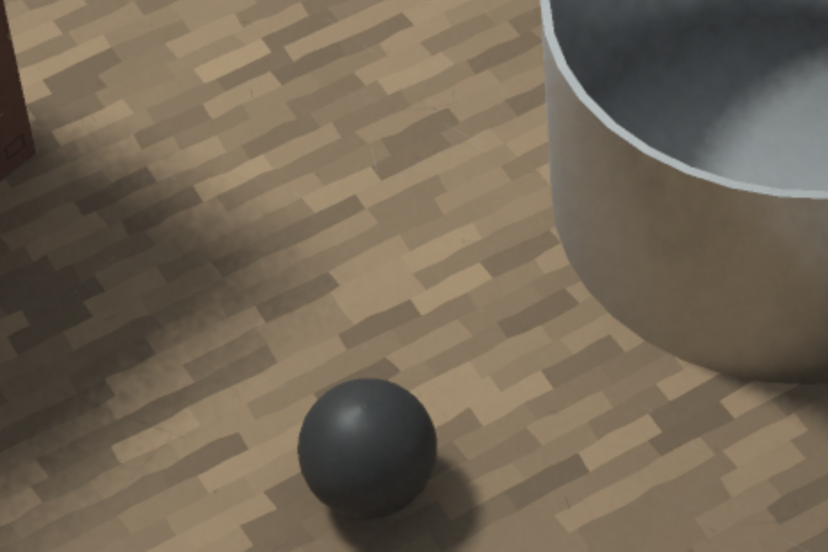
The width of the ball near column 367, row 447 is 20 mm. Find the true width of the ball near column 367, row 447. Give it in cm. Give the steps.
Actual span = 2.0 cm (from the question)
There's nothing to calculate: the width is 2.0 cm.
